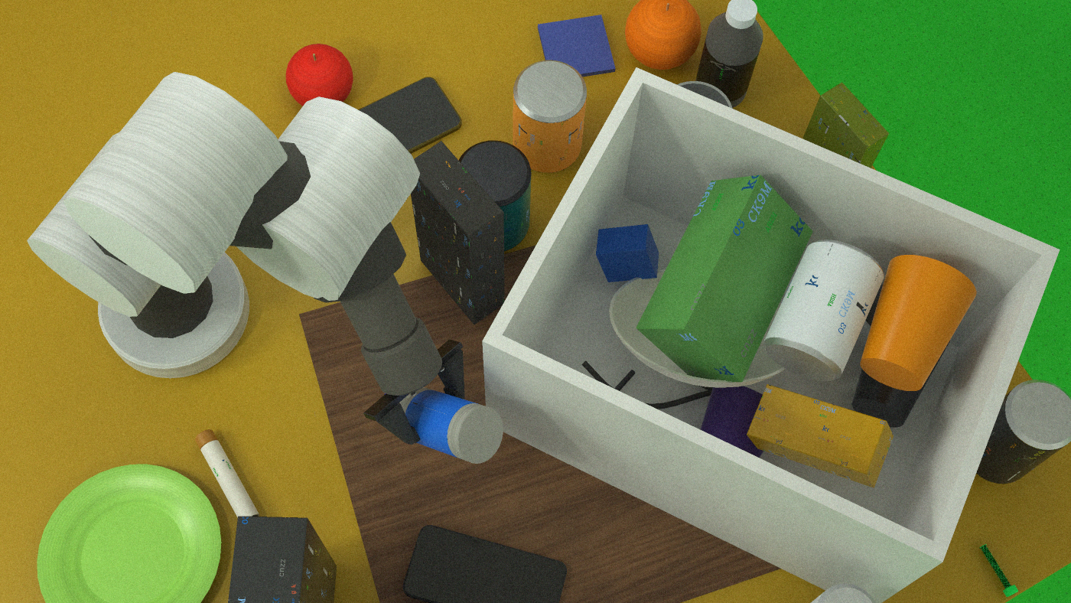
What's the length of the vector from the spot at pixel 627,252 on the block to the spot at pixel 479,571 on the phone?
33.6 cm.
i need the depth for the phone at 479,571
117.7 cm.
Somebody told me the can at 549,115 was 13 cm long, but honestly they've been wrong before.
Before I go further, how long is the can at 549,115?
12.1 cm.
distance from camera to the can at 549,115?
125.8 cm.
